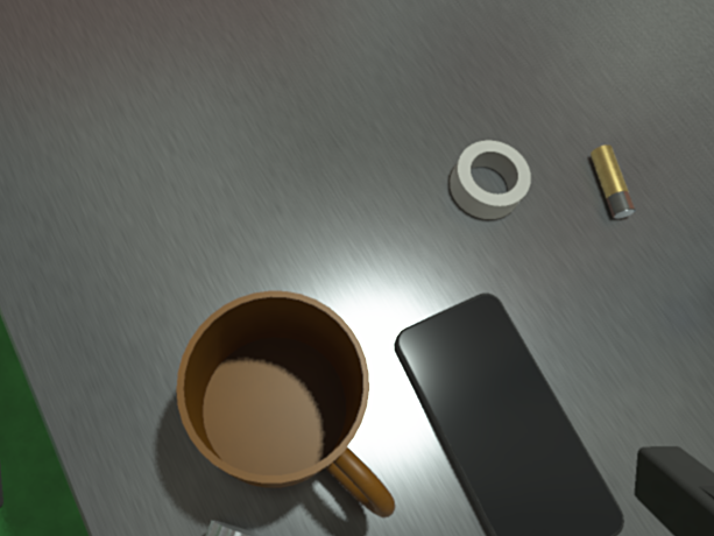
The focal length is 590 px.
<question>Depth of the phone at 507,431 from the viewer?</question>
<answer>About 337 millimeters from the camera.</answer>
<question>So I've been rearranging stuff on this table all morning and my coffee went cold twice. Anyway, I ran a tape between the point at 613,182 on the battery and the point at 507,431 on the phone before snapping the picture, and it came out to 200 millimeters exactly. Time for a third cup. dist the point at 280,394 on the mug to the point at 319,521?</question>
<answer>Straight line: 75 millimeters.</answer>
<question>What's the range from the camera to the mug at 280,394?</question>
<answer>The depth is 358 millimeters.</answer>
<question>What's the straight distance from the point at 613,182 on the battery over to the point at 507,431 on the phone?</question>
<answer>You said it's 200 millimeters.</answer>
